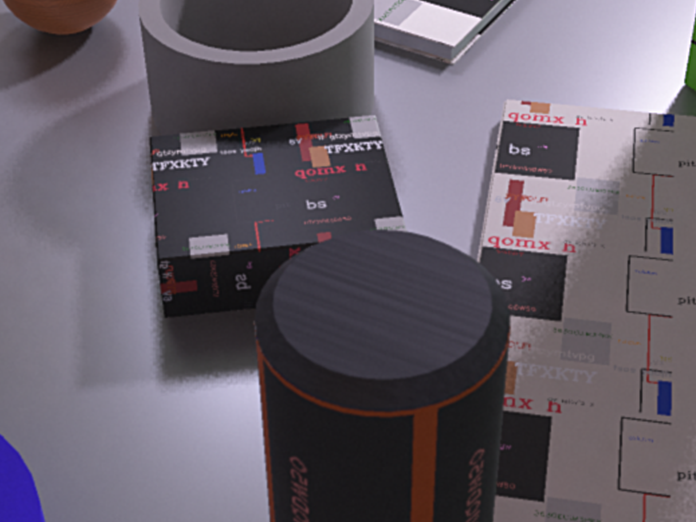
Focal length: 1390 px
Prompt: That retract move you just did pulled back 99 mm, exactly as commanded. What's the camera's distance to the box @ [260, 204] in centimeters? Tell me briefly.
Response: Roughly 47.9cm from the viewpoint.

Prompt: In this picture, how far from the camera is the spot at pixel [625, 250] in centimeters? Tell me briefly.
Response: About 48.6cm from the camera.

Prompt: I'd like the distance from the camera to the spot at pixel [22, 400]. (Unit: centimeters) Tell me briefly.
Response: About 44.8cm.

